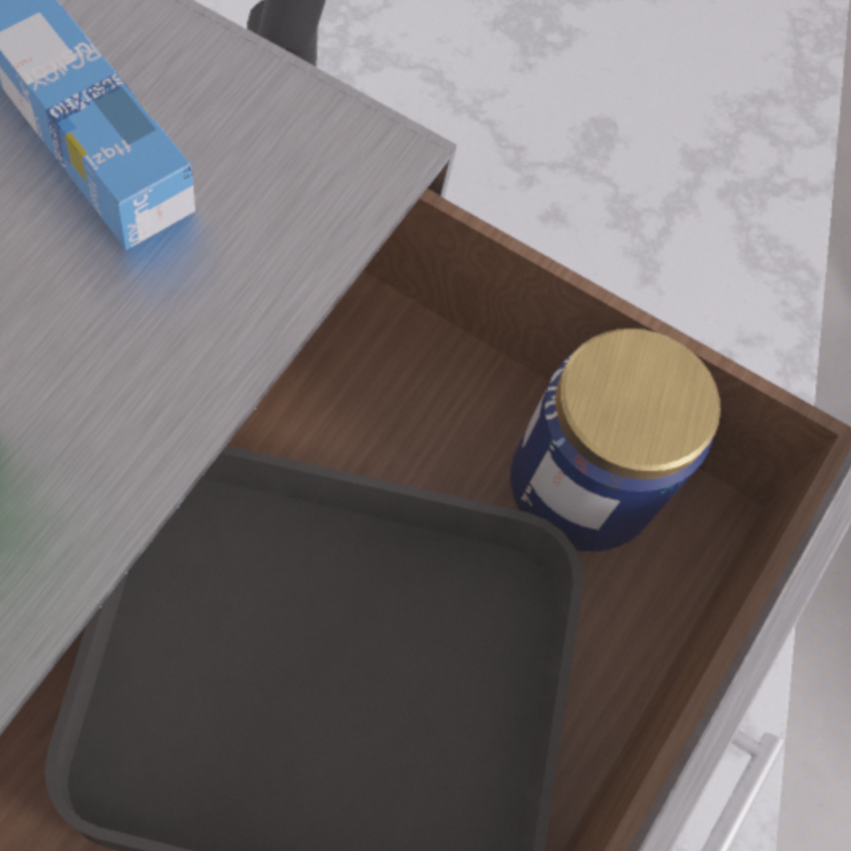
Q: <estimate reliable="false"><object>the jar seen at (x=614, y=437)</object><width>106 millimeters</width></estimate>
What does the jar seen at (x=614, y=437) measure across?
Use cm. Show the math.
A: Distance ≈ 60.8 cm
Endpoints: (547, 390), (682, 483)
Size in the image = √((682 - 547)² + (483 - 390)²) = 164 px
Focal length ≈ 1190 px
Physical size = distance · size in the image / focal length = 60.8 · 164 / 1190 = 8.4 cm
